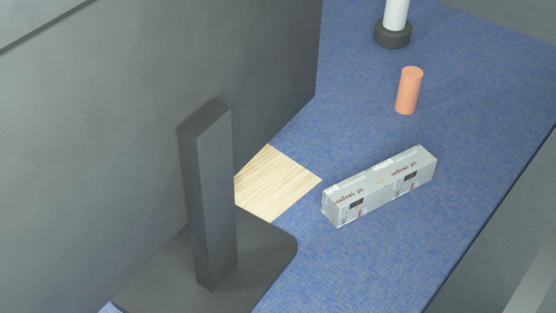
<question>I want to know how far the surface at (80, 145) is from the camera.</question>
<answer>Roughly 18.9 inches from the viewpoint.</answer>
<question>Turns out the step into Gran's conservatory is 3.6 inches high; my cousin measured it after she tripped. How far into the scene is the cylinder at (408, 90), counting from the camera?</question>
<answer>About 39.4 inches.</answer>
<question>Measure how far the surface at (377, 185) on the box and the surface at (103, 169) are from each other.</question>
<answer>It's about 17.7 inches.</answer>
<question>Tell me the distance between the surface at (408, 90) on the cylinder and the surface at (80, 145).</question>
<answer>Approximately 25.7 inches.</answer>
